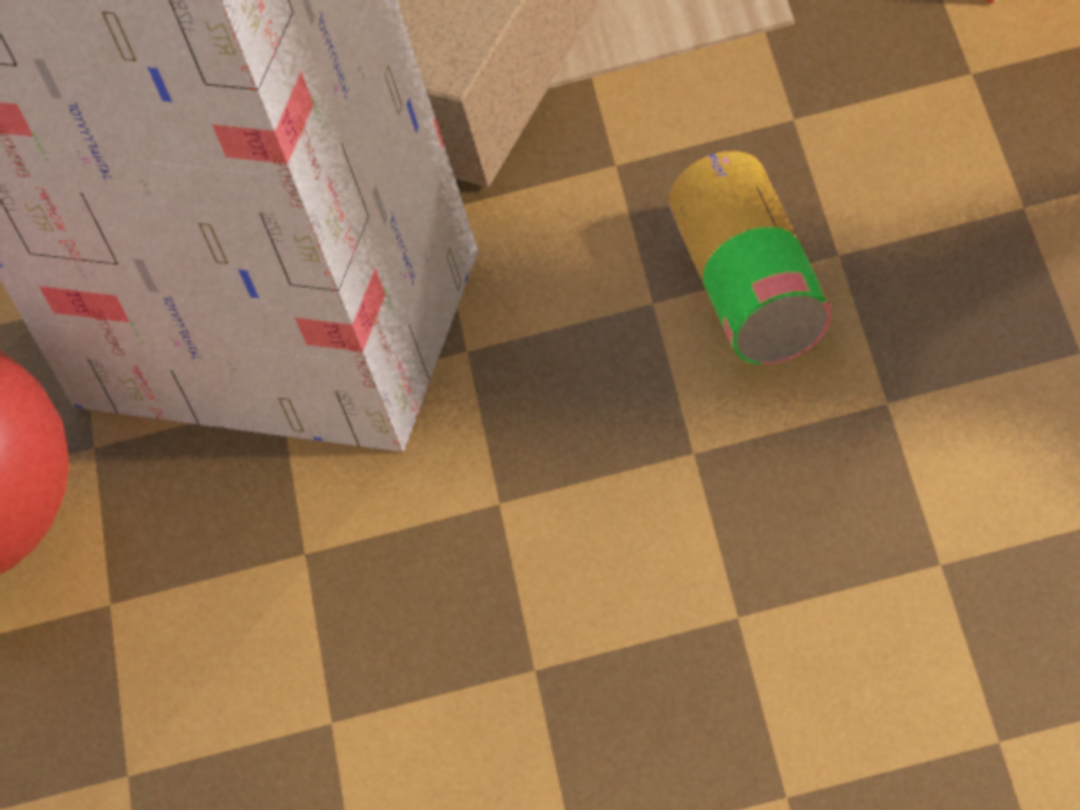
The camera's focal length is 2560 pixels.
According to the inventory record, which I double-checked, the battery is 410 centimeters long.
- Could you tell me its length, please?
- That 410 centimeters doesn't fit this picture. I'd estimate 6 centimeters.
